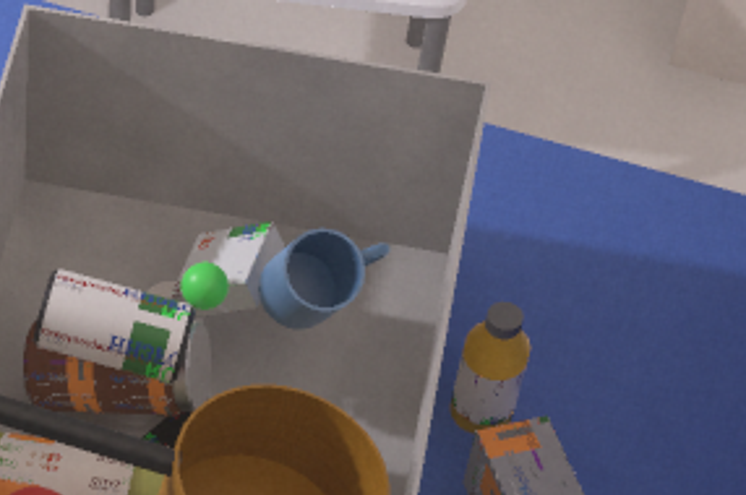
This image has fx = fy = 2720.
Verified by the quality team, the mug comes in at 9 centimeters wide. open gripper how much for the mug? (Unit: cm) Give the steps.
True size ≈ 9.0 cm (as stated)
No estimate is needed, so the answer is 9.0 cm.
